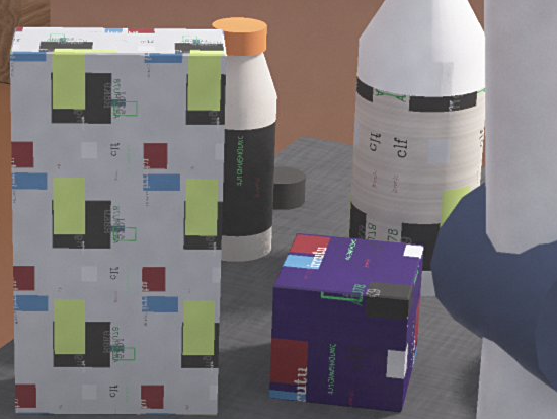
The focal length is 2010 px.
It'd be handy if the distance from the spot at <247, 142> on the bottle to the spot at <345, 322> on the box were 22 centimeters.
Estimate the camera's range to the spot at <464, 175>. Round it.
Looks like 108 centimeters.
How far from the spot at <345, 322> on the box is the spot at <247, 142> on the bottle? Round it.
I'd say 19 centimeters.
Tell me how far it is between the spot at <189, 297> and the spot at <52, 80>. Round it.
Roughly 12 centimeters in a straight line.
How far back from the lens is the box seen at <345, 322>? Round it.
95 centimeters from the camera.
